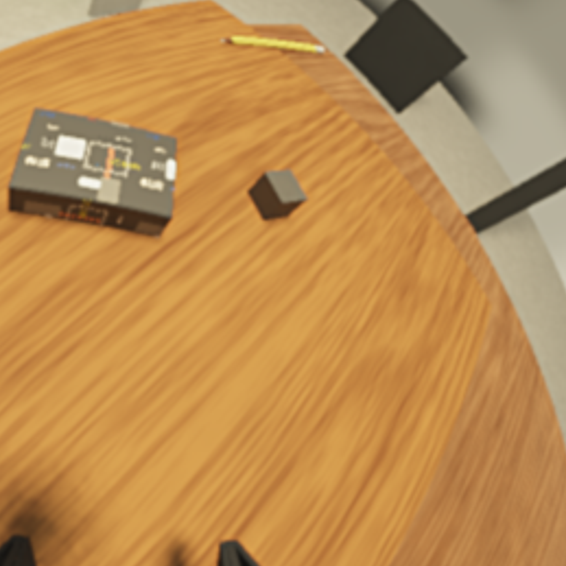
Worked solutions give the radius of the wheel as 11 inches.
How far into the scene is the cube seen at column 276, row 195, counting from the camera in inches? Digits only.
9.3
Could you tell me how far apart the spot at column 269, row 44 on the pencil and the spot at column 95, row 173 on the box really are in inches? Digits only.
10.3
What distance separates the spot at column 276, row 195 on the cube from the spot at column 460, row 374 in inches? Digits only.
8.1
